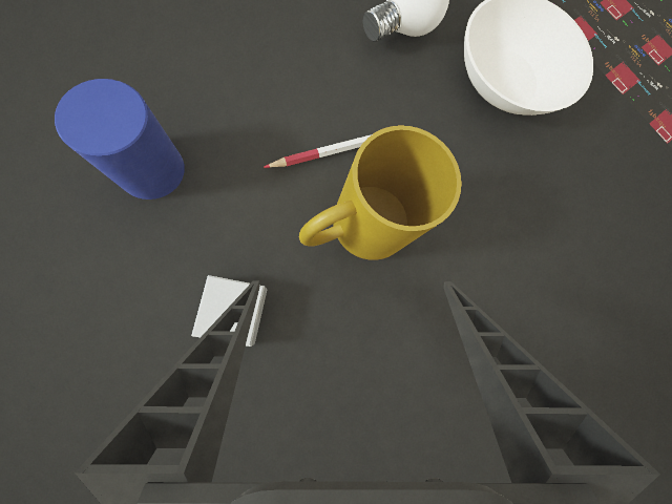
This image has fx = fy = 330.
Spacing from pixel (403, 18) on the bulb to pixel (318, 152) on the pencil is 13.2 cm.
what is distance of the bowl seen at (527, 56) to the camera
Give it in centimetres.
The depth is 31.4 cm.
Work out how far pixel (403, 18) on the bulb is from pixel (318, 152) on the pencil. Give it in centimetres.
From what you told me, 13.2 cm.
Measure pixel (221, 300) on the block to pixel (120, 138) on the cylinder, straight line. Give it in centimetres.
10.9 cm
